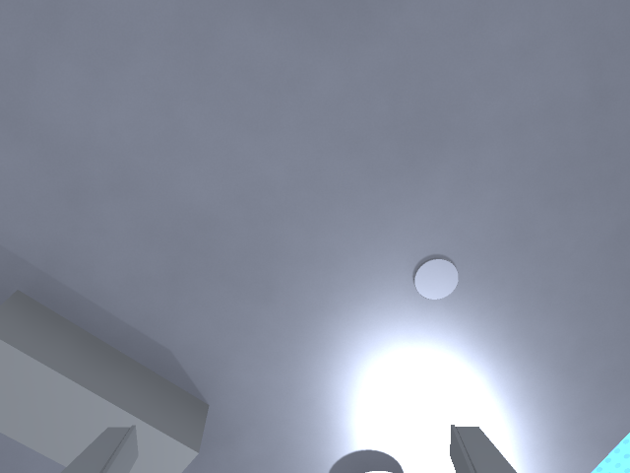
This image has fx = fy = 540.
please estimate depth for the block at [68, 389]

Roughly 25.9 cm

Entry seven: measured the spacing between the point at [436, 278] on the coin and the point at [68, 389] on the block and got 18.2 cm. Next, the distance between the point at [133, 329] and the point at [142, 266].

Roughly 3.6 cm

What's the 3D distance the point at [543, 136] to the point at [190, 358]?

Roughly 20.8 cm

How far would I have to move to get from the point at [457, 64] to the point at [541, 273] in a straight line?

Roughly 11.5 cm

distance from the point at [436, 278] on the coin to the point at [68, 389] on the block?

18.2 cm

